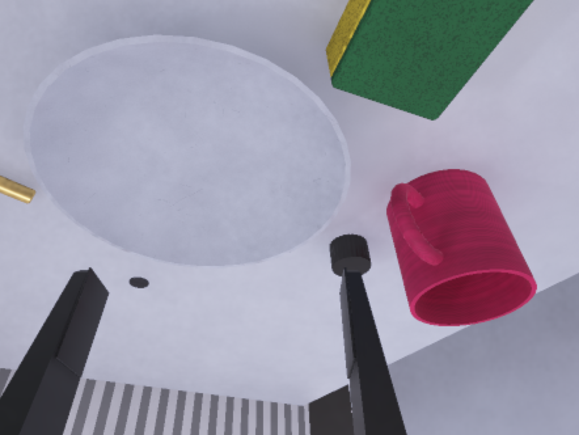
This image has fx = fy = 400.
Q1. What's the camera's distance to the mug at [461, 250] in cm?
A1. 23.8 centimetres

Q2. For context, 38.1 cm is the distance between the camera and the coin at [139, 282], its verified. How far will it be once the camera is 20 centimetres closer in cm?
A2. 18.1 centimetres

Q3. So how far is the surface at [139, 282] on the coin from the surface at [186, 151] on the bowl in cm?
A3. 18.3 centimetres

